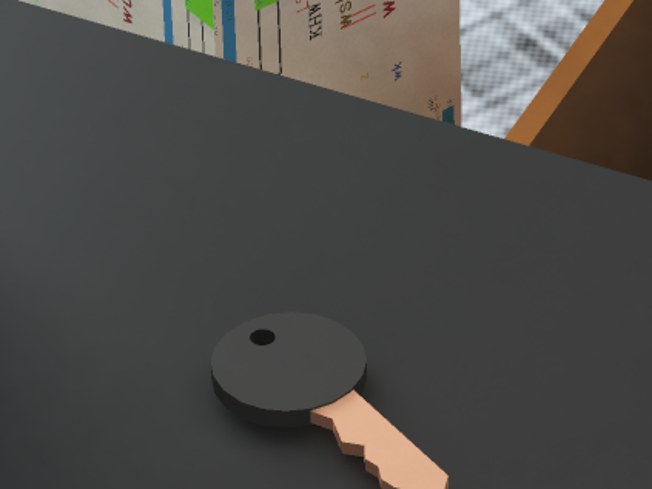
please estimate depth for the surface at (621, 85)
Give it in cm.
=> 128.1
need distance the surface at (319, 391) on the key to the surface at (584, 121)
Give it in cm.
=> 34
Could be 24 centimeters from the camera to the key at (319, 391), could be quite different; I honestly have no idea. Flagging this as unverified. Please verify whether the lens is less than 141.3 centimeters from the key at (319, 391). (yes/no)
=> yes
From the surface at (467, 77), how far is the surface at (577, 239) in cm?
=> 49
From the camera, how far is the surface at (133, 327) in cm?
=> 95.2
